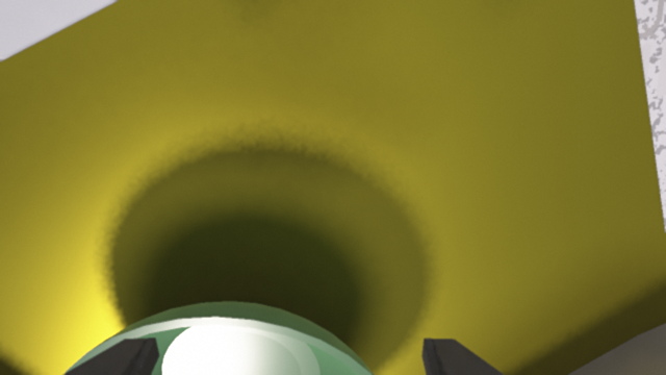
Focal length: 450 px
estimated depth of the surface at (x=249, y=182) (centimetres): 15.3
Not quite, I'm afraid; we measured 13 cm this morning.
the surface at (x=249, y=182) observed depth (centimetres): 13
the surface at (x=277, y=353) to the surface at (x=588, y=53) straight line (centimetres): 13
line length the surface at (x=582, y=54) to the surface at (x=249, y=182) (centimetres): 9.6
